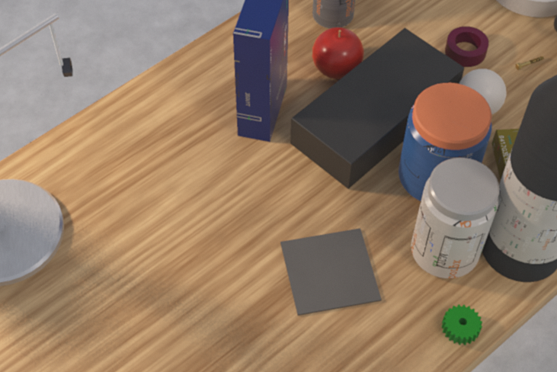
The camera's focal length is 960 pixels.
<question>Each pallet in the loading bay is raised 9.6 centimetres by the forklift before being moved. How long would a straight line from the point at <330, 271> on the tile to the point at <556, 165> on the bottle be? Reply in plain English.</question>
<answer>Estimated: 27.8 centimetres.</answer>
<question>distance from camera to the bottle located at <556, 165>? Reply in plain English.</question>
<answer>About 85.4 centimetres from the camera.</answer>
